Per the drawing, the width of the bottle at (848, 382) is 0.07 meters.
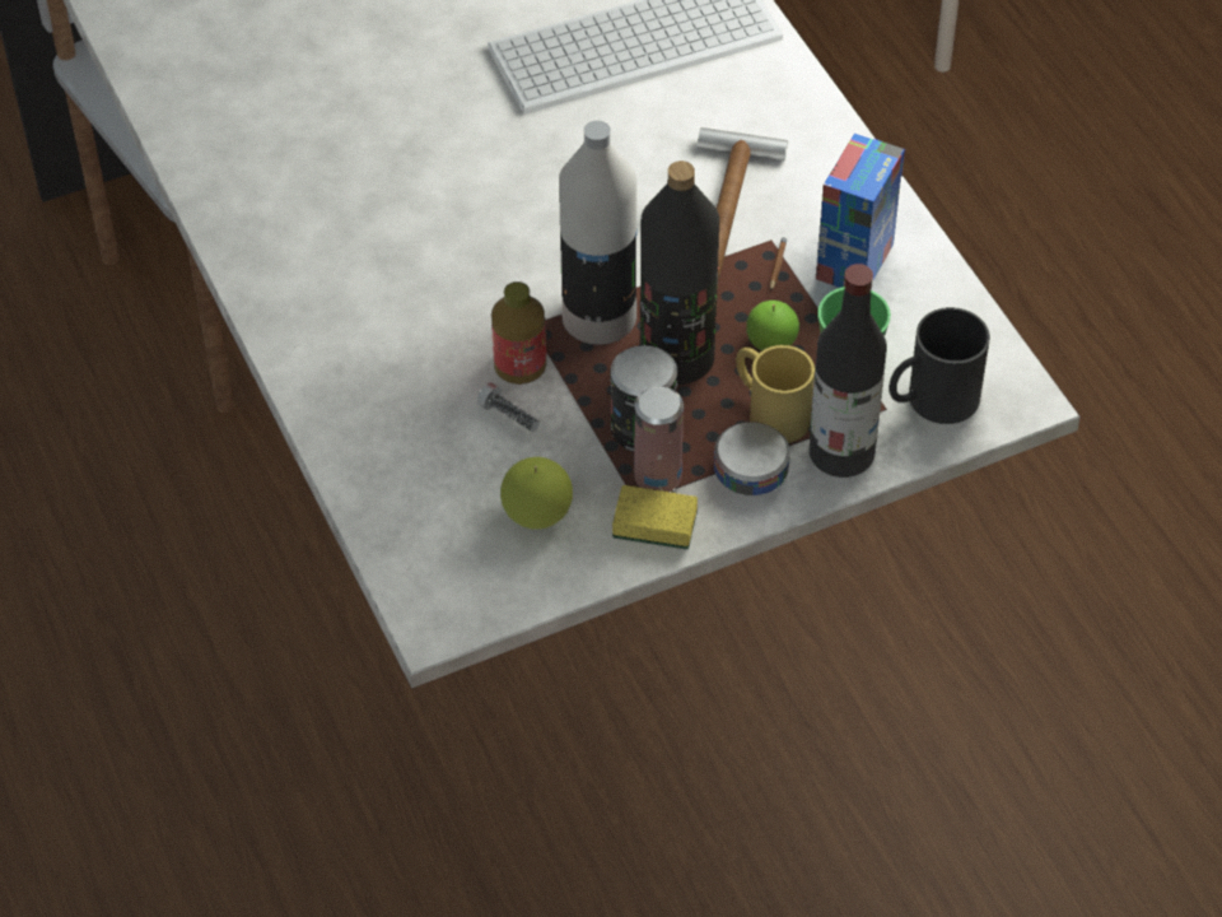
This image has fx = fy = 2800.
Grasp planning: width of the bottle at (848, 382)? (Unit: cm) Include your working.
Real size: about 7.0 cm, as given
So the width is 7.0 cm.
